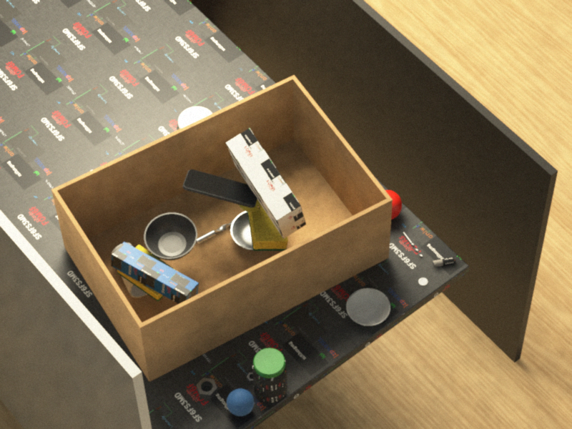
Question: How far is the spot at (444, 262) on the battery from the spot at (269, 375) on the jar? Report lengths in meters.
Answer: They're about 0.52 m apart.

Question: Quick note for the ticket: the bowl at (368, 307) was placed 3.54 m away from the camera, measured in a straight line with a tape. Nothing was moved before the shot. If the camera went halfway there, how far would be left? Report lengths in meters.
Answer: That would be 1.77 m.

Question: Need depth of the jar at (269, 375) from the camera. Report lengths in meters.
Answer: Depth: 3.32 m.

